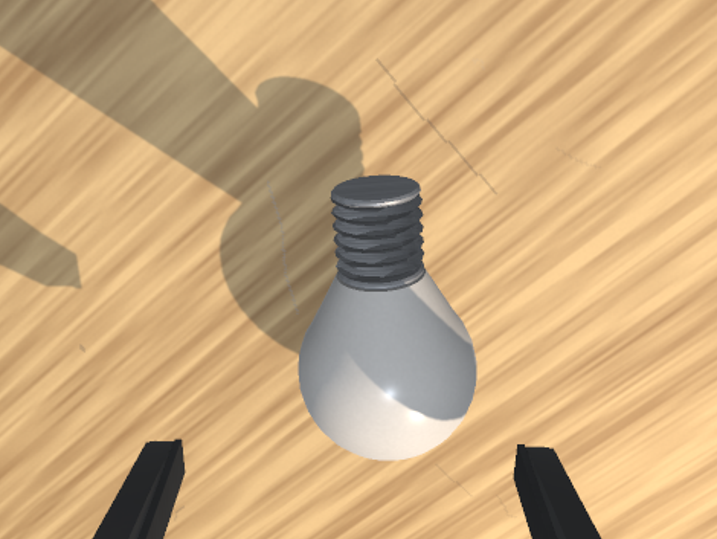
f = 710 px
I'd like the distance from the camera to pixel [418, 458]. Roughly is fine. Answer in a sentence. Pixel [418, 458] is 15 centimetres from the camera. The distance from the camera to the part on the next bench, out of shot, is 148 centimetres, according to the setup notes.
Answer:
The depth is 15 centimetres.
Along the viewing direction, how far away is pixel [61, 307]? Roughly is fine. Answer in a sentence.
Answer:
It's 13 centimetres away.
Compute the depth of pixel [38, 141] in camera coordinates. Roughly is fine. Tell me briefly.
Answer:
12 centimetres.
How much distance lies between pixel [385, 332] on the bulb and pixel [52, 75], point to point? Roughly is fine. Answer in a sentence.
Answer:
It comes to 7 centimetres.
